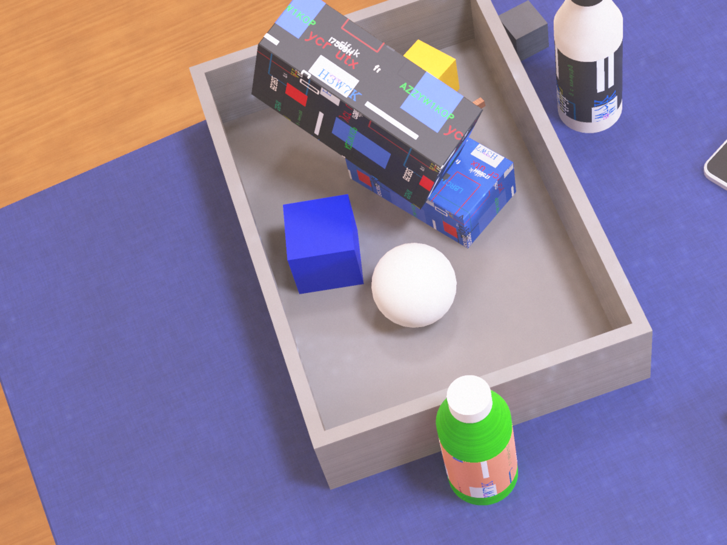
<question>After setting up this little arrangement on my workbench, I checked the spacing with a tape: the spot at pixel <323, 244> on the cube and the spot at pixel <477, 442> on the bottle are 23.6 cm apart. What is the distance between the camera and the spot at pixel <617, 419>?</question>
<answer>approximately 114.8 cm</answer>
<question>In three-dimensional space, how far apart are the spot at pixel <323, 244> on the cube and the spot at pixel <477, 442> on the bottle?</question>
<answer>23.6 cm</answer>
